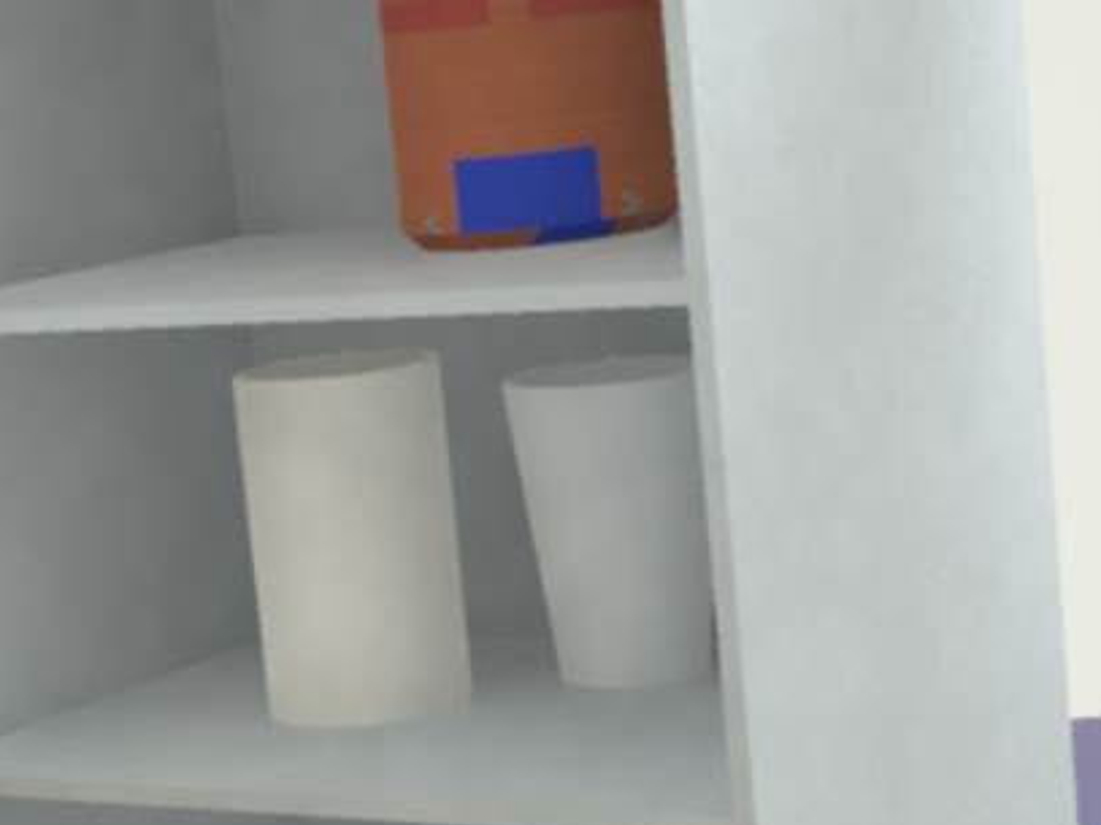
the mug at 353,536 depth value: 1.071 m
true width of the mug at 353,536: 0.065 m
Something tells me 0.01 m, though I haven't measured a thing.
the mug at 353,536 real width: 0.065 m
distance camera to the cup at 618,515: 1.077 m
